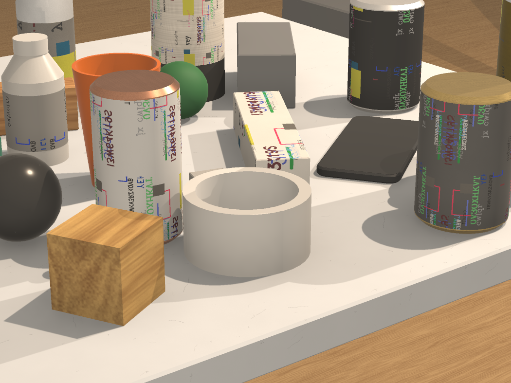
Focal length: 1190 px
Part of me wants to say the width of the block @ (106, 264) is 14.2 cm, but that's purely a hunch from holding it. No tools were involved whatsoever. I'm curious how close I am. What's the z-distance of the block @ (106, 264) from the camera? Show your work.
True span ≈ 7.8 cm
Endpoints: (48, 266), (164, 263)
Span in the image = √((164 - 48)² + (266 - 263)²) = 116 px
Depth = focal length · true span / span in the image = 1190 · 7.8 / 116 = 80.0 cm
